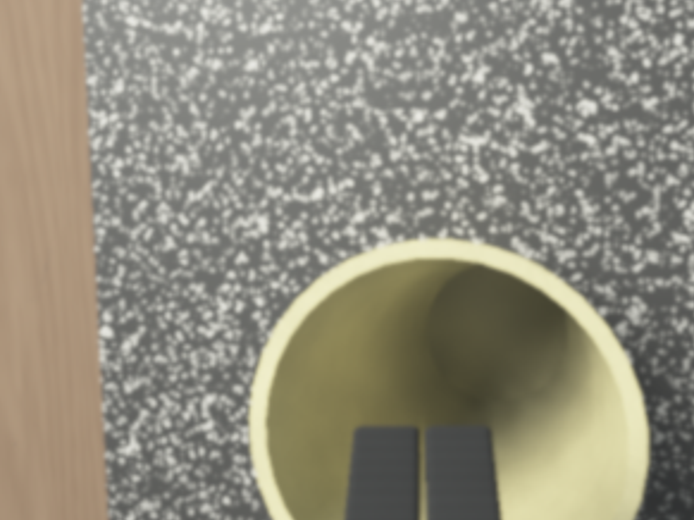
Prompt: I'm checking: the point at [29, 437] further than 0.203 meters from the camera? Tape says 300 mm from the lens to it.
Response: Yes

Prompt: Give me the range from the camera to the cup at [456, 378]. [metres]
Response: 0.248 meters

